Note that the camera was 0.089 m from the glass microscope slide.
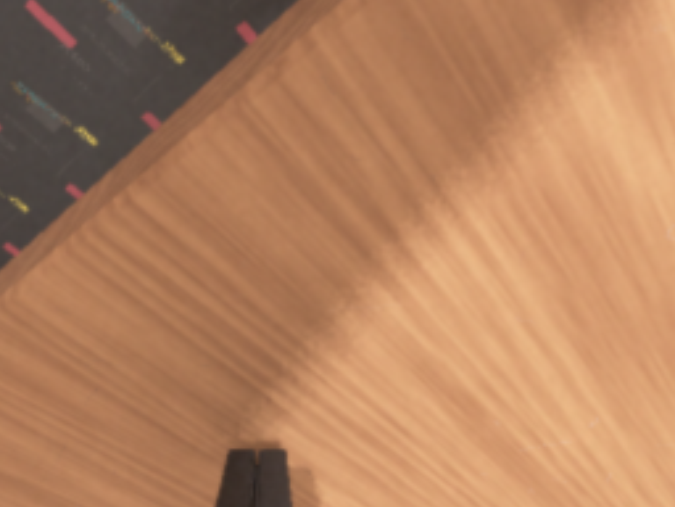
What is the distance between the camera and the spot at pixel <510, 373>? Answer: Approximately 0.117 m
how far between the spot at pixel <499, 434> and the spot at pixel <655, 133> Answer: Approximately 0.081 m
